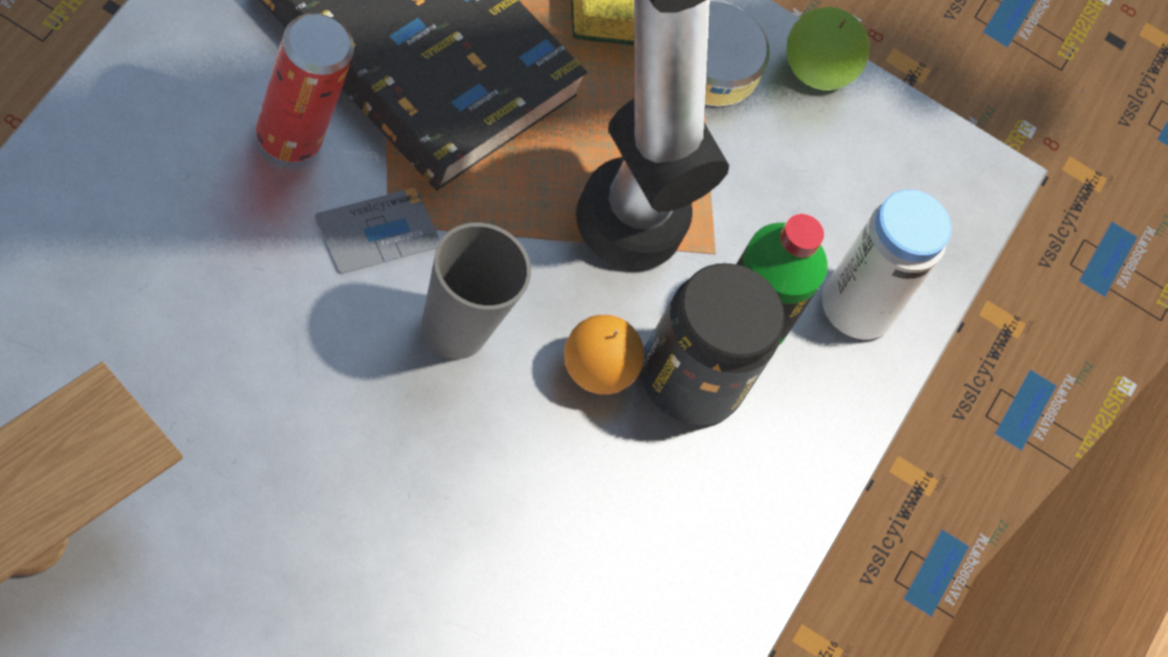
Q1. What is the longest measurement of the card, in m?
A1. 0.08

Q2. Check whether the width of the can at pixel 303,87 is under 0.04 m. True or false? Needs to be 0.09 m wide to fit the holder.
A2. false

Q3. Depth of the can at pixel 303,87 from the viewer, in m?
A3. 2.23

